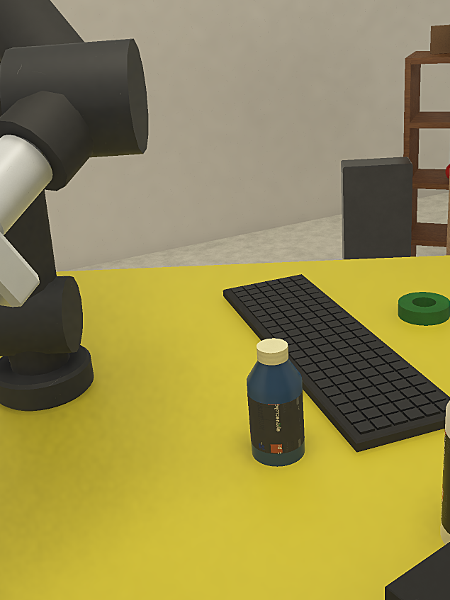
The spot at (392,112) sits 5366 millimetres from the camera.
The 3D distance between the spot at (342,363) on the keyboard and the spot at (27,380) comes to 489 millimetres.
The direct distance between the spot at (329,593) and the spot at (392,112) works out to 5013 millimetres.
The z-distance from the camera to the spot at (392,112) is 5366 millimetres.
